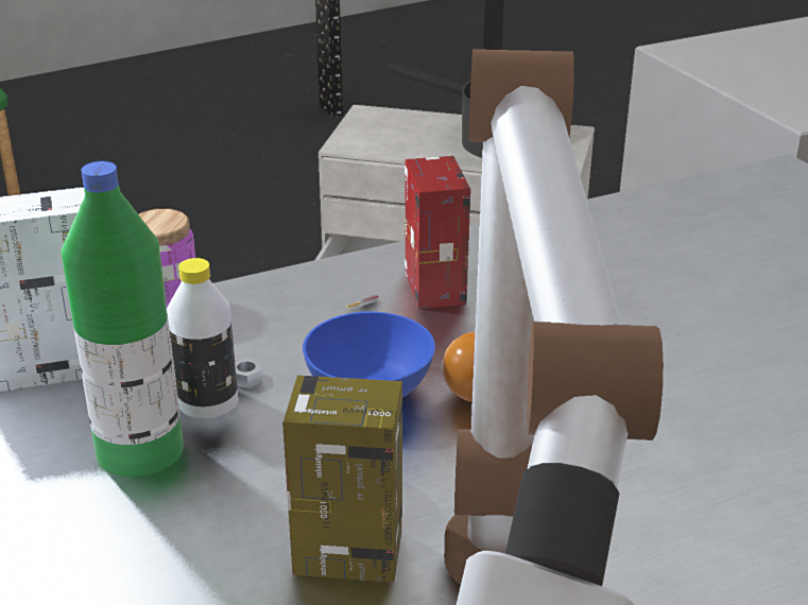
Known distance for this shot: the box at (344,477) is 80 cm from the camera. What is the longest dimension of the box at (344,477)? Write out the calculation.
Depth = 80.0 cm (your figure)
Edges: (342, 378), (342, 577)
Apparent size = 577 - 378 = 199 px
Focal length ~ 1230 px
Physical size = depth * apparent size / focal length = 80.0 * 199 / 1230 = 12.9 cm
